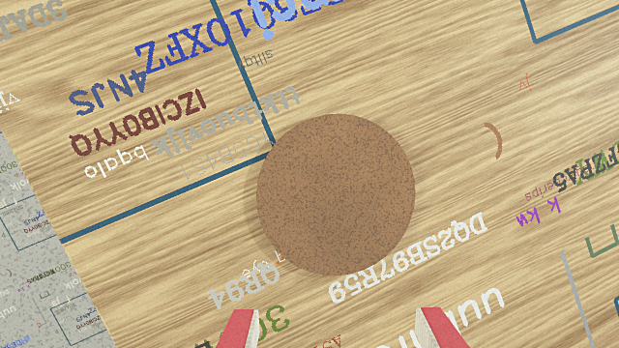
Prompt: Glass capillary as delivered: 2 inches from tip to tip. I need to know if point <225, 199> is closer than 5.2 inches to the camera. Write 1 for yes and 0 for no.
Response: 0

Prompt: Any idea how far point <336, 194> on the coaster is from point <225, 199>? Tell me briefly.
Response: That's roughly 2.5 inches.

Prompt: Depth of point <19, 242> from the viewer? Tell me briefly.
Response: 32.9 inches or so.

